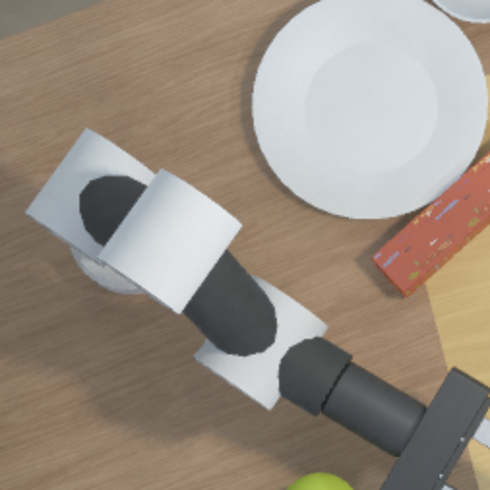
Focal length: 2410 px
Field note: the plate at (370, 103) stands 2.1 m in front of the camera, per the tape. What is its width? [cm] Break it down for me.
Depth ≈ 210.0 cm, as given
Edges: (265, 156), (473, 52)
Apparent size = sqrt((473 - 265)^2 + (156 - 52)^2) = 233 px
Real size = depth * apparent size / focal length = 210.0 * 233 / 2410 = 20.3 cm
